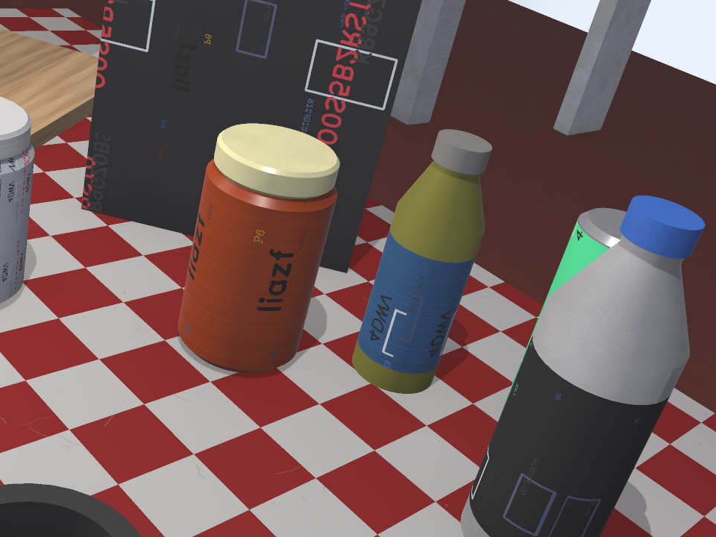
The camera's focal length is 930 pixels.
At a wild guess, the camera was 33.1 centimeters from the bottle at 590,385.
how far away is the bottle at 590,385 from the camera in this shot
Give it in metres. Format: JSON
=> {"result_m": 0.39}
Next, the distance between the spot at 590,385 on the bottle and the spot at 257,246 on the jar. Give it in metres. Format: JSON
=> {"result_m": 0.186}
